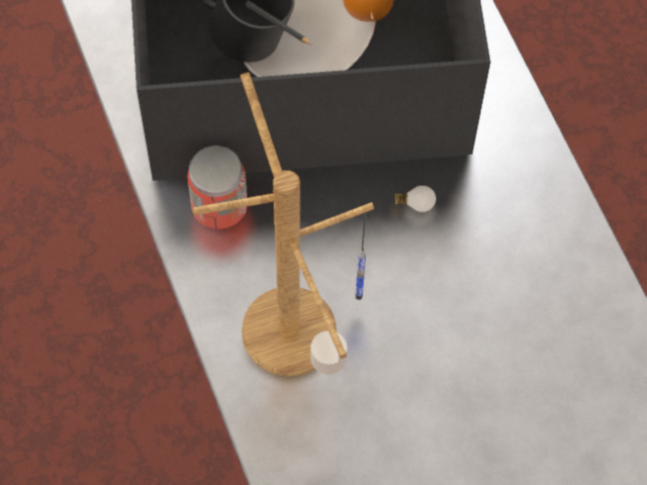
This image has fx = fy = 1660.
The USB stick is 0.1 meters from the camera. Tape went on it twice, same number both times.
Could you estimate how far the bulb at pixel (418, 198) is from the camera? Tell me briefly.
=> That's 2.01 meters.
